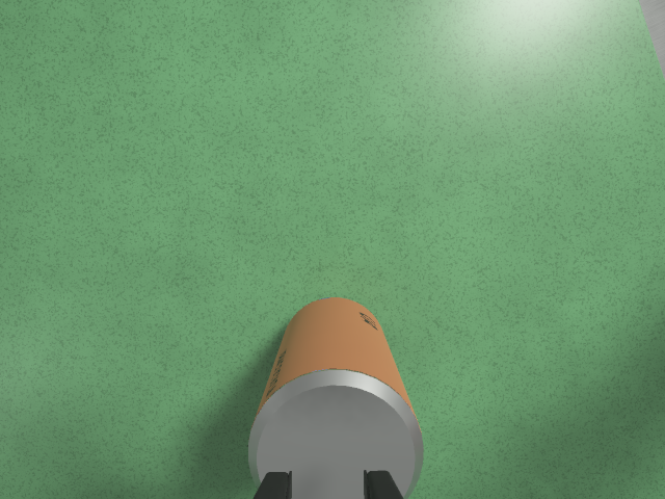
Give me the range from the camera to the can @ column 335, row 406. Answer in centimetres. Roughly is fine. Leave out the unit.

15

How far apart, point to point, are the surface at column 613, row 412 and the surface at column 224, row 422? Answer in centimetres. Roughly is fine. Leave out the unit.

26

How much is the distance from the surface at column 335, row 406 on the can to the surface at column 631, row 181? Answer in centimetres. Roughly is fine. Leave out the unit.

24

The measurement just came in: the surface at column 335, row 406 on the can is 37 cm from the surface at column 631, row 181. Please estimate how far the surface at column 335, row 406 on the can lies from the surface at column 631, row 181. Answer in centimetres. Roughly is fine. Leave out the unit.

37

